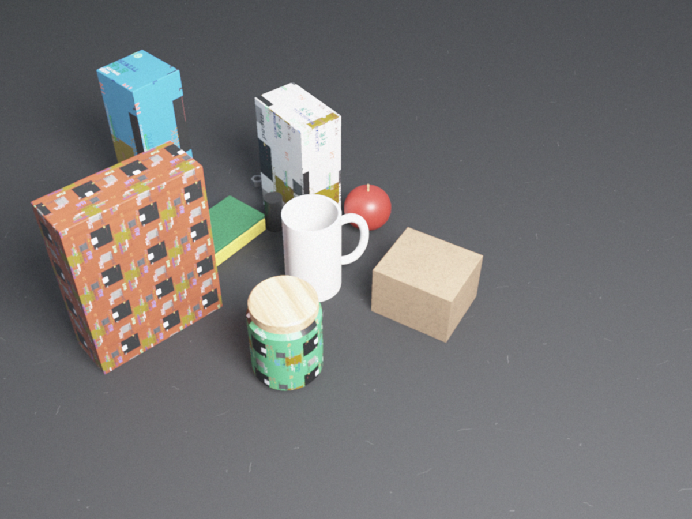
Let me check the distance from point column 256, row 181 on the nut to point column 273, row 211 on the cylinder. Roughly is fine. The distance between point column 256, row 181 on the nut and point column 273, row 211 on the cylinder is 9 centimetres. 9 centimetres
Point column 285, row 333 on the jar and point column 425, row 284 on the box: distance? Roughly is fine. 15 centimetres
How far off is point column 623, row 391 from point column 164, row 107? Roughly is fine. 53 centimetres
